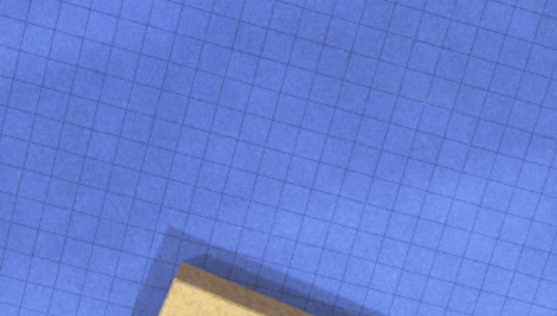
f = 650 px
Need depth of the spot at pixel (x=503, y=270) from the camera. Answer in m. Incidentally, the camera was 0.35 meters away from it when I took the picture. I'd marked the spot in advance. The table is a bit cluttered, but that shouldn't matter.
No need to estimate: it's 0.35 meters.

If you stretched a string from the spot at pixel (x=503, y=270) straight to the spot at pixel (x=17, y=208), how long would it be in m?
0.259 meters

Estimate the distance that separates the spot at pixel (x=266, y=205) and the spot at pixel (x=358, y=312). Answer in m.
Straight line: 0.077 meters.

